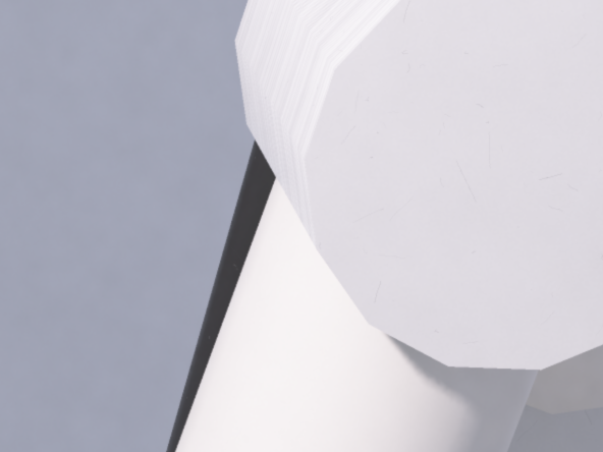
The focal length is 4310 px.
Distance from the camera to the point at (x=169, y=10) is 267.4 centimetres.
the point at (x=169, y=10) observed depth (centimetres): 267.4
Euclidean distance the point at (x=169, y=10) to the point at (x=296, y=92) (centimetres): 192.3
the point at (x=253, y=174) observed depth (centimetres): 118.5
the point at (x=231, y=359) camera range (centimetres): 78.2
